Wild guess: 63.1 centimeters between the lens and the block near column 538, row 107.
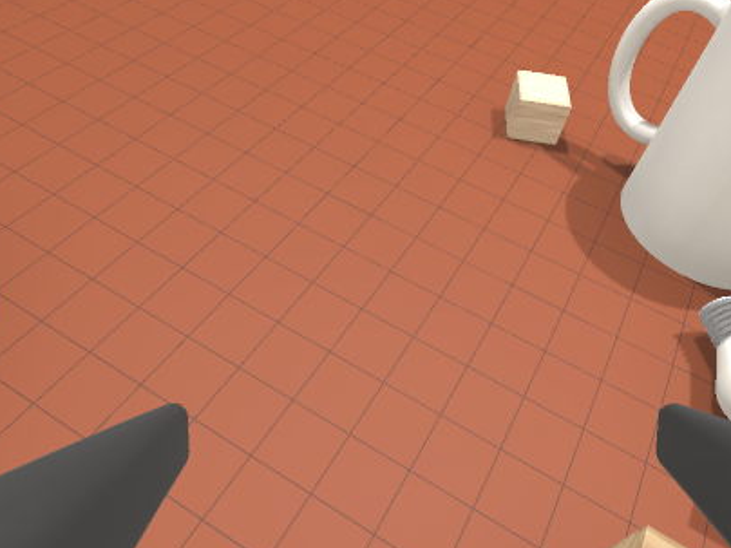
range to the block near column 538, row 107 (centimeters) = 29.1
